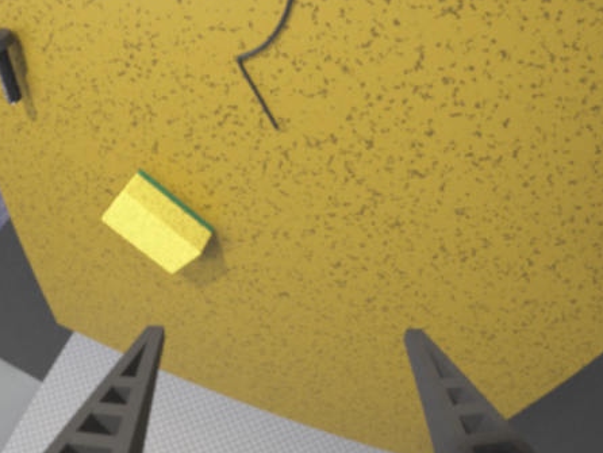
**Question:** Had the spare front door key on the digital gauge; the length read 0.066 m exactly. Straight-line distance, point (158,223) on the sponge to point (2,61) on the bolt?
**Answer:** 0.201 m.

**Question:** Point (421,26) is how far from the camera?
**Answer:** 0.246 m.

